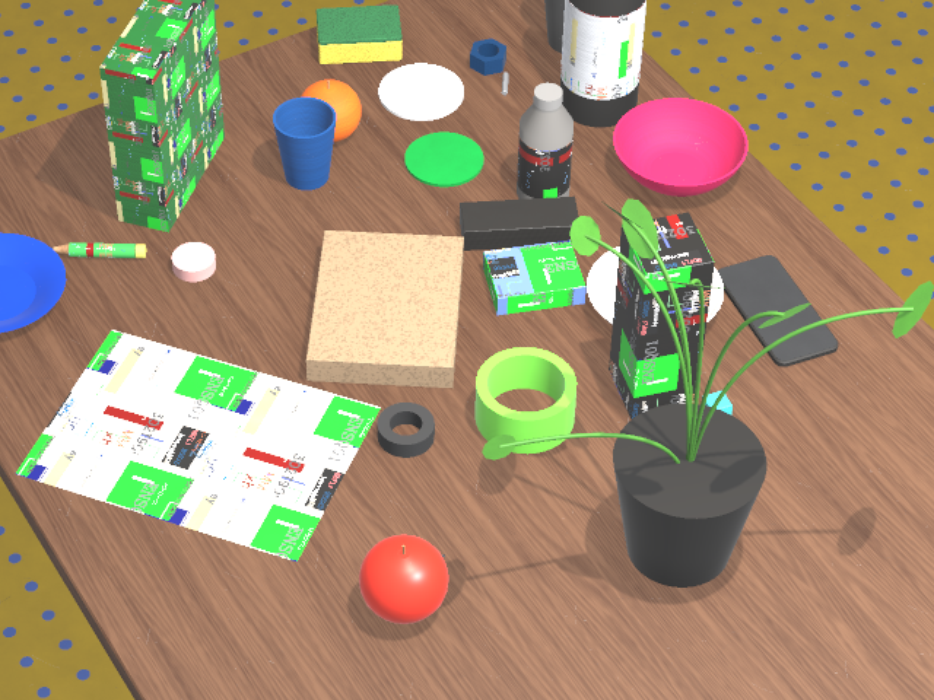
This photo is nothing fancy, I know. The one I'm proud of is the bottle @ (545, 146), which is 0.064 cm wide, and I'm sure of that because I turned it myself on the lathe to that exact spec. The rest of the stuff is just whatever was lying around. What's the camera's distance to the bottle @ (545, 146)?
Looks like 242 cm.
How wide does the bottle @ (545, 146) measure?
About 6 cm, going by the photo. Is 0.064 cm a typo?
